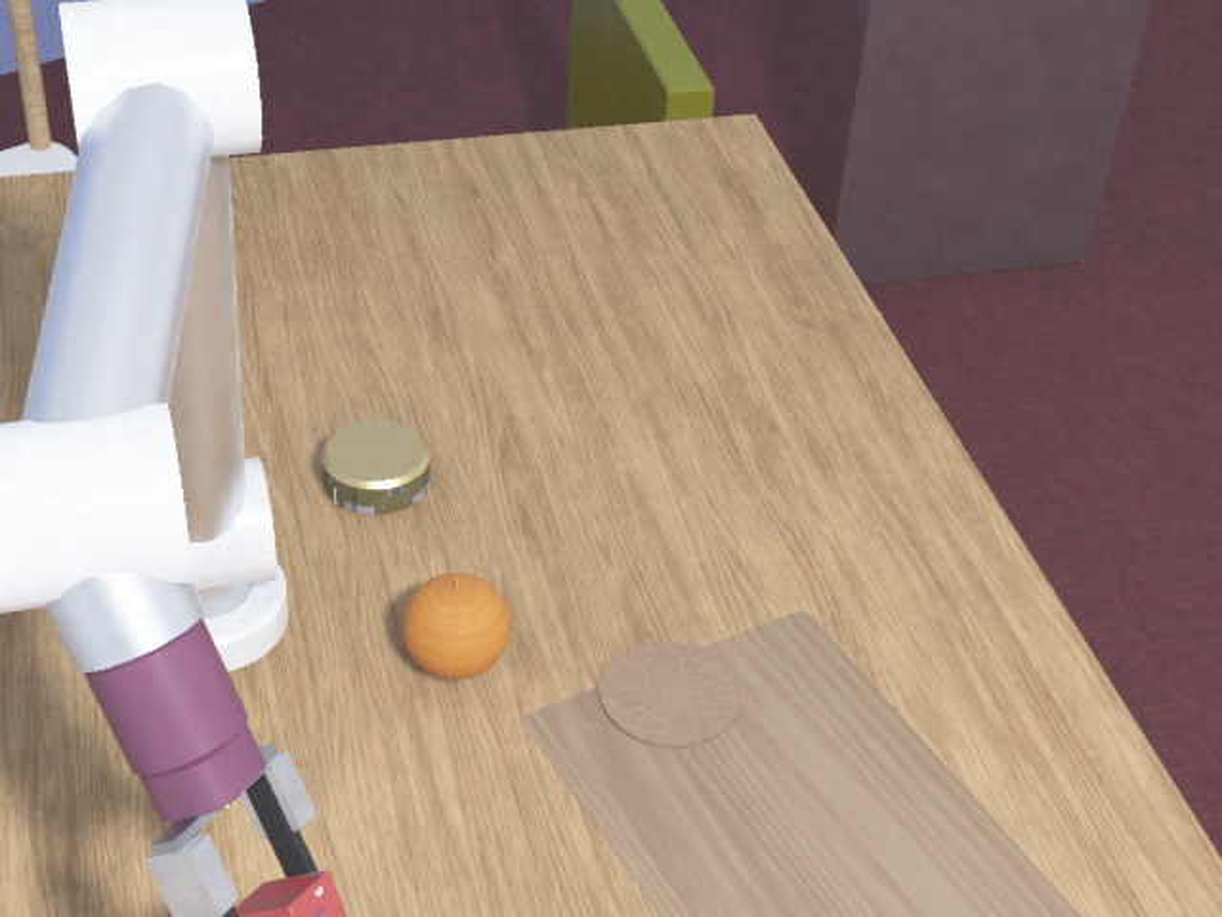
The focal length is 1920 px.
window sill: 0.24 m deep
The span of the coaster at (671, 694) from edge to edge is 0.1 m.
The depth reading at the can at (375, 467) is 1.49 m.
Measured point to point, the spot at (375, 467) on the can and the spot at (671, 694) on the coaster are 0.3 m apart.
